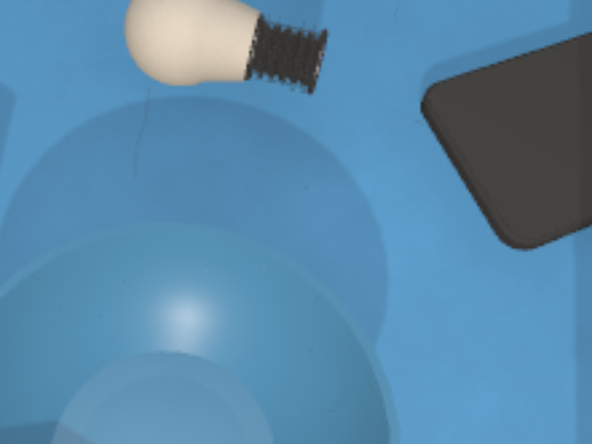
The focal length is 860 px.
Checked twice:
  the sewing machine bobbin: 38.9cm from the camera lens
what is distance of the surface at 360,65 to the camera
Approximately 34.9cm.

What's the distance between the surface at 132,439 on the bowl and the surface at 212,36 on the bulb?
Approximately 14cm.

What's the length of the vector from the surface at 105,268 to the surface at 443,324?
Approximately 11.9cm.

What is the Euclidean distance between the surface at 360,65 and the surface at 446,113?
Approximately 4.1cm.

